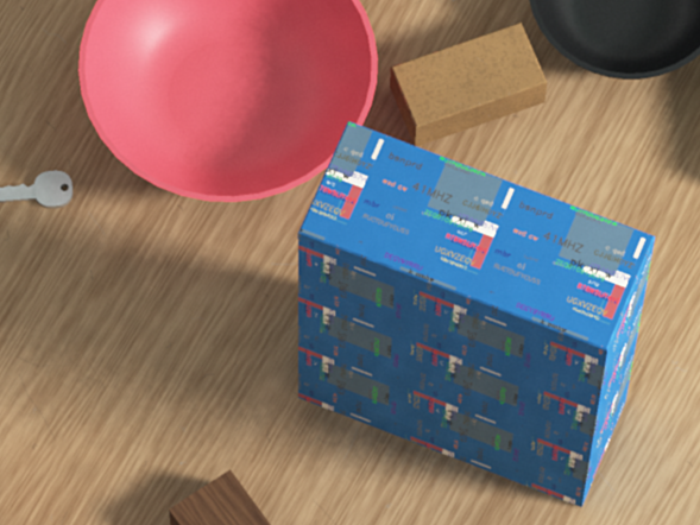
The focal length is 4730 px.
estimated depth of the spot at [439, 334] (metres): 2.16
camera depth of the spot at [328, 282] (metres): 2.16
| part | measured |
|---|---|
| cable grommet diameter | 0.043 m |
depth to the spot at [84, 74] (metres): 2.34
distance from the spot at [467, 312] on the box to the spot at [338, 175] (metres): 0.09
